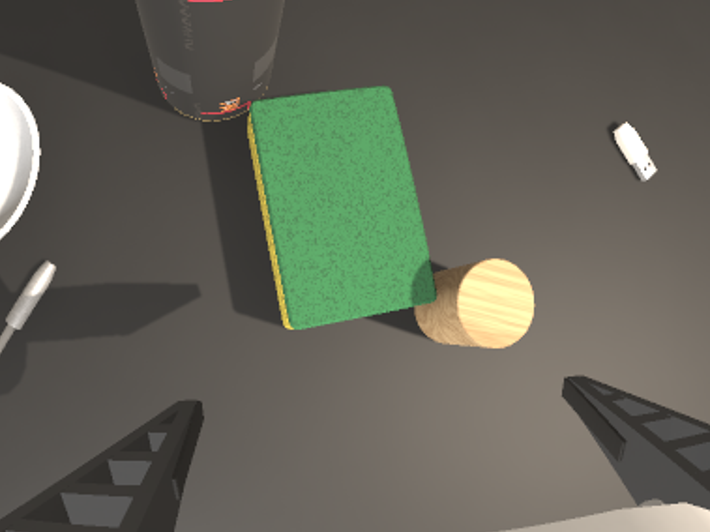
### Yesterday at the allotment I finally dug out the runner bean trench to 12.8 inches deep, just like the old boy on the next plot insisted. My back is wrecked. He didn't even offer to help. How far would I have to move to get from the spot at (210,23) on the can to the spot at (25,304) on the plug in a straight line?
approx. 5.6 inches

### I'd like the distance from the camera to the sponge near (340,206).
approx. 8.4 inches

